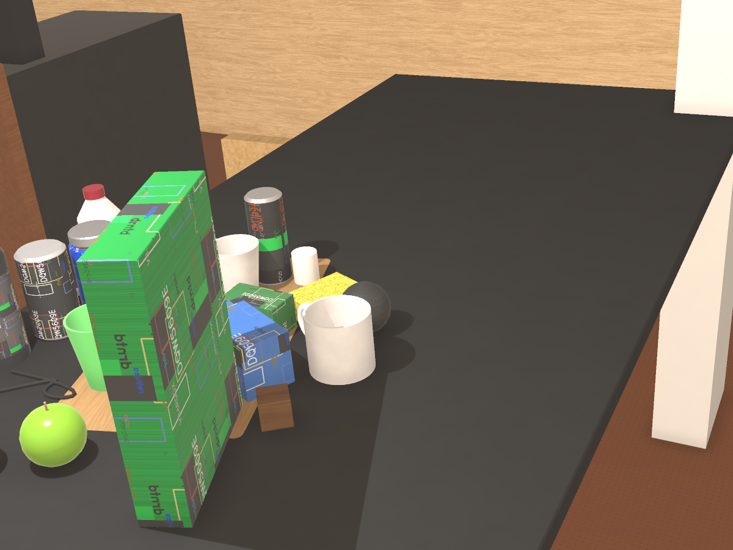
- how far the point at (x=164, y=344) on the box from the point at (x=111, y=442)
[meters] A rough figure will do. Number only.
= 0.26
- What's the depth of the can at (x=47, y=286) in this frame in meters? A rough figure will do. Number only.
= 1.24
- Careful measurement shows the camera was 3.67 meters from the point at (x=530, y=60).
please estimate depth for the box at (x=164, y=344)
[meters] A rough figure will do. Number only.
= 0.85
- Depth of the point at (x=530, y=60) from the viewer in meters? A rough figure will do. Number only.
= 3.67
